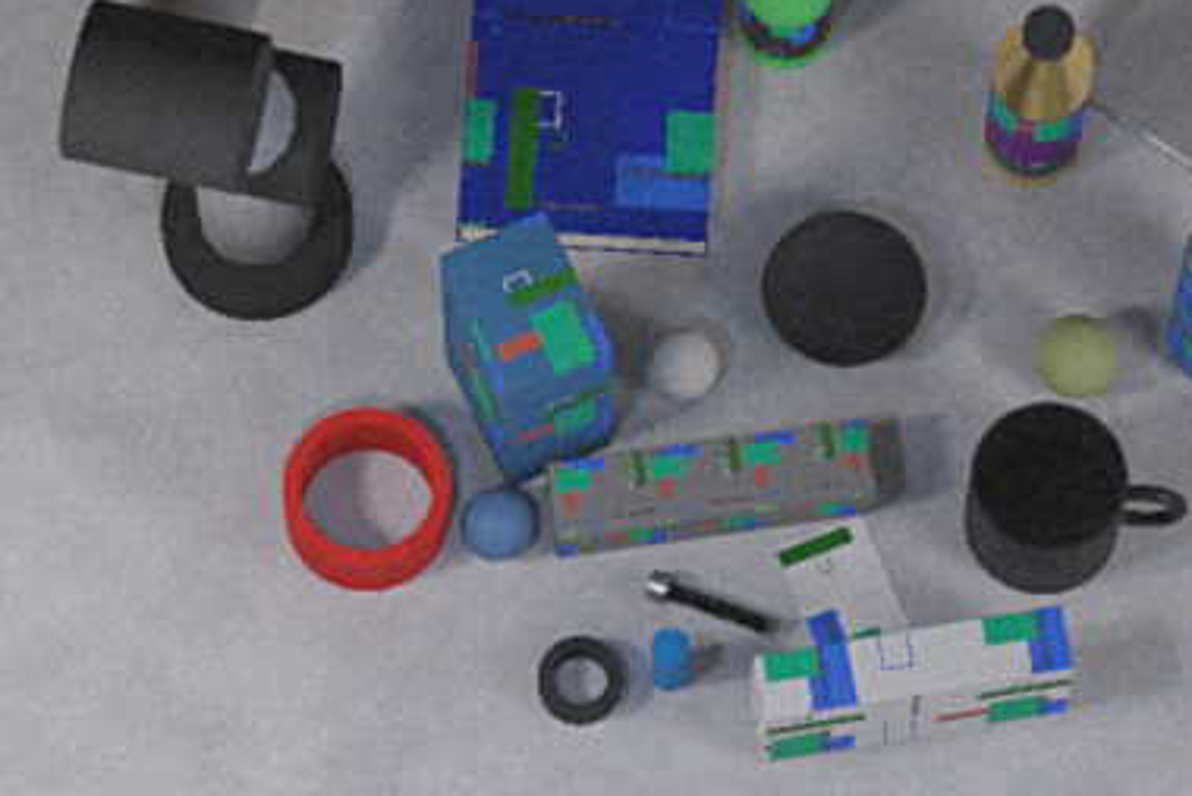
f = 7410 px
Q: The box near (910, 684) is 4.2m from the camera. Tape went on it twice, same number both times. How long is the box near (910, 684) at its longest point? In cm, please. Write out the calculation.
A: Distance ≈ 420.0 cm (from the question)
Edge pixels: (753, 710), (1069, 657)
Span in the image = √((1069 - 753)² + (710 - 657)²) = 320 px
Real span = distance × span in the image / focal length = 420.0 × 320 / 7410 = 18.1 cm
